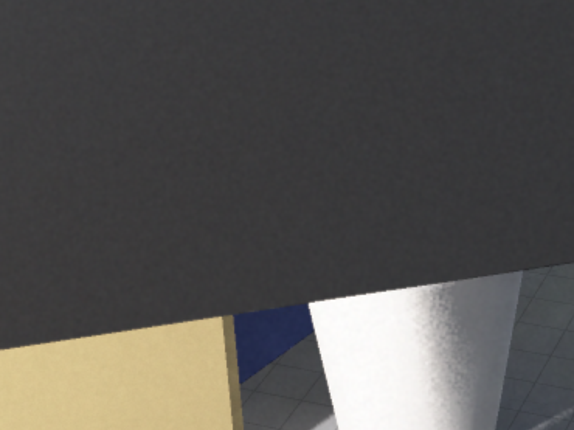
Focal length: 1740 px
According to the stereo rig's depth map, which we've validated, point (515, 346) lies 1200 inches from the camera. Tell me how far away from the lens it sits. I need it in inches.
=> Roughly 24.2 inches. The 1200 inches figure must have the wrong number or unit.
